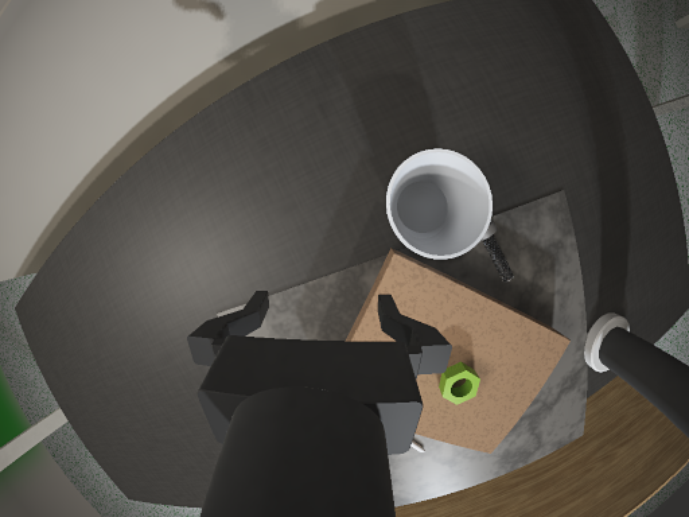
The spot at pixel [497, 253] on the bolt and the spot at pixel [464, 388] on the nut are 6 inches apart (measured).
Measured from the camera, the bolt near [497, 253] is 11.7 inches away.
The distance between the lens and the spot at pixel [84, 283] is 15.1 inches.
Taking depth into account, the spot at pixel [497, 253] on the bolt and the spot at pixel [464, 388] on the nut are 6 inches apart.
